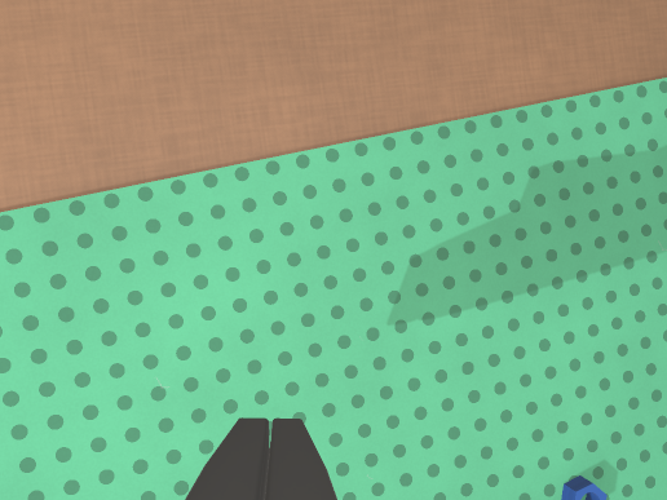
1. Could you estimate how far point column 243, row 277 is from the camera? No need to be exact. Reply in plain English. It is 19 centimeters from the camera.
19 centimeters.
